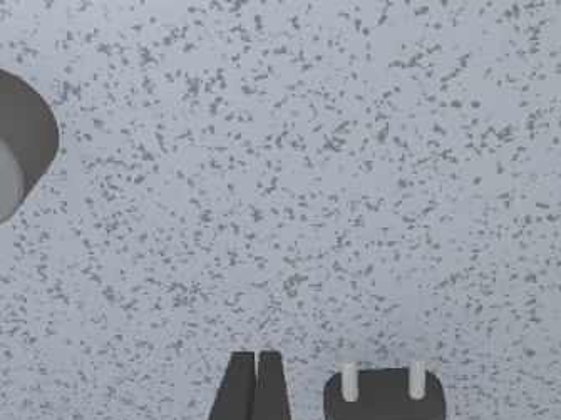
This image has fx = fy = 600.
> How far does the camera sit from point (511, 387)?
0.183 m from the camera.
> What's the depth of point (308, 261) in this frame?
Somewhere near 0.159 m.
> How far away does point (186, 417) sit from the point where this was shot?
0.197 m.
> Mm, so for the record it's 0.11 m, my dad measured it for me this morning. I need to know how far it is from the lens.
0.11 m, as you mentioned.
